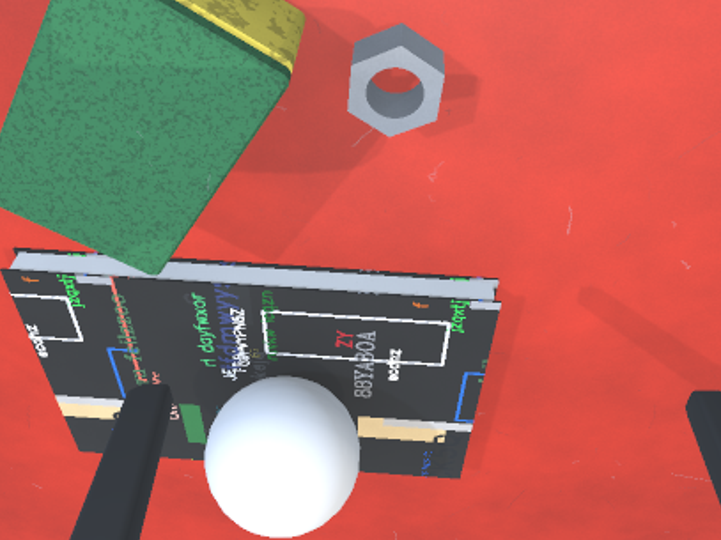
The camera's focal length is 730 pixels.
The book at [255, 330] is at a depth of 28.1 cm.
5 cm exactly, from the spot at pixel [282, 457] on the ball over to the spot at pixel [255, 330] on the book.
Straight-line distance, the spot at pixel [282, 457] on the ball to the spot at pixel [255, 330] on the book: 5 cm.
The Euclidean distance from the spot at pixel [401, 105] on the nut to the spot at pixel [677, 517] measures 29.3 cm.
